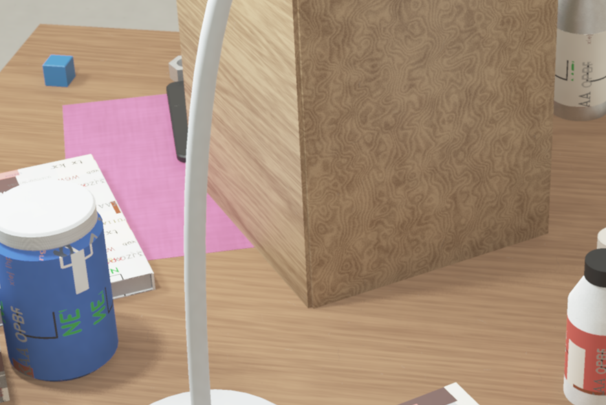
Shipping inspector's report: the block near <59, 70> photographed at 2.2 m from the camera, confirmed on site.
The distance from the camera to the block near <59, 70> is 2.2 m.
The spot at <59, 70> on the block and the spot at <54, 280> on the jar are 0.684 m apart.
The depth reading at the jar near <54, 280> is 1.572 m.
